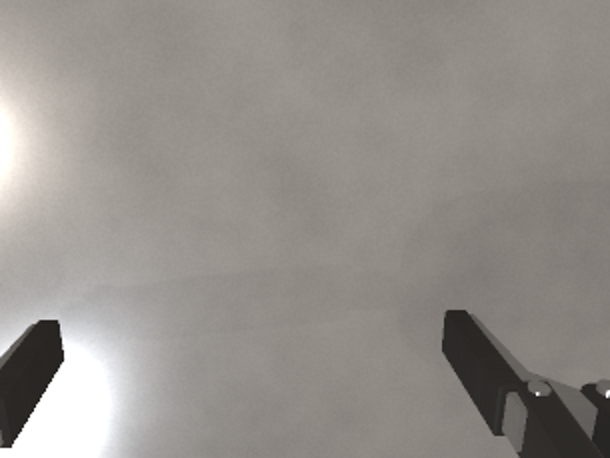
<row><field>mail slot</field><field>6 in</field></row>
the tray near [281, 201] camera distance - 6 in
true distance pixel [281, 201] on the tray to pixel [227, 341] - 2 in
